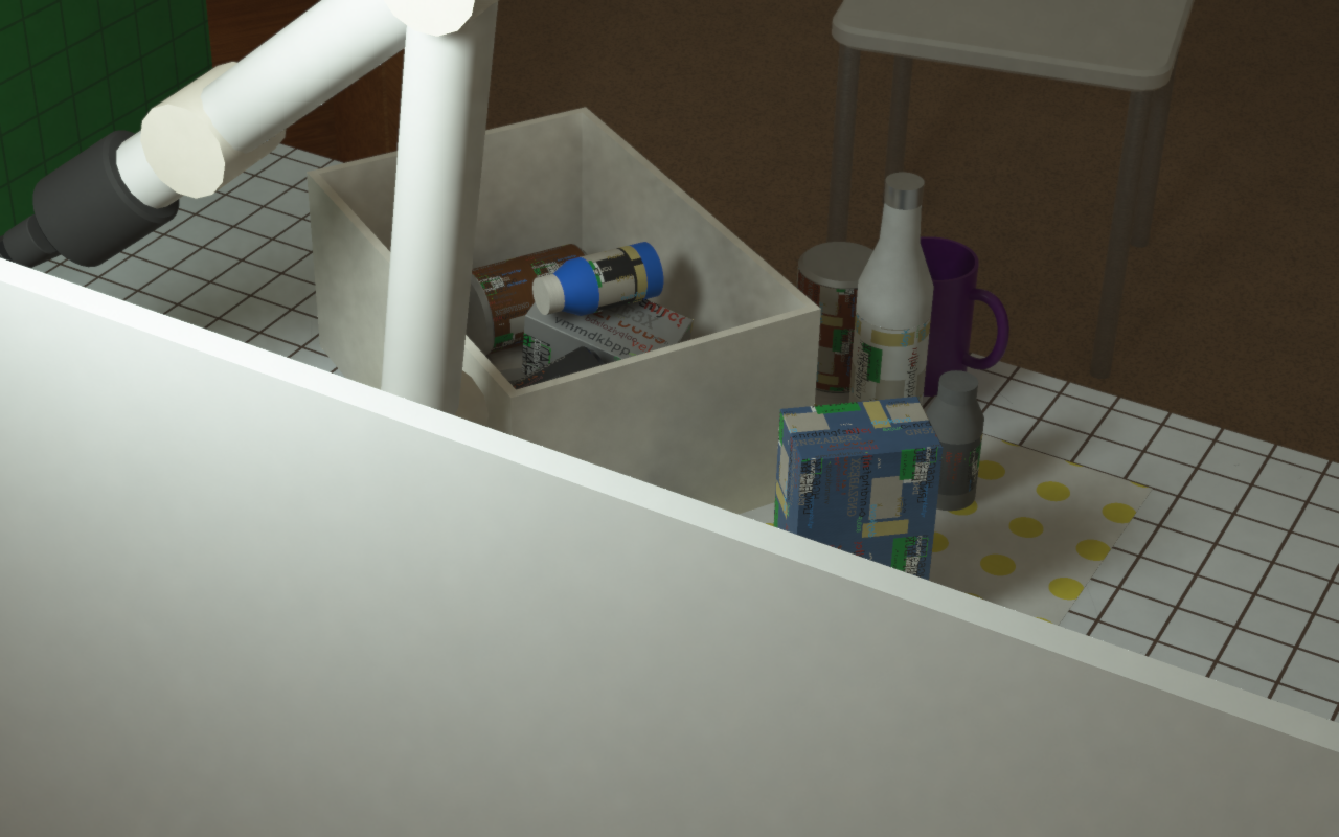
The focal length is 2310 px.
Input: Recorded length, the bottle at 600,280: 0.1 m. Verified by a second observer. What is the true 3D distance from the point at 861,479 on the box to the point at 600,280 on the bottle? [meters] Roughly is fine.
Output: ~0.3 m.
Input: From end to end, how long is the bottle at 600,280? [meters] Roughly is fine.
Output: 0.1 m.
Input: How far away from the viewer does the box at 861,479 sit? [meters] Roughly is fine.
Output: ~1.5 m.
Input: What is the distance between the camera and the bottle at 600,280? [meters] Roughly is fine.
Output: ~1.7 m.
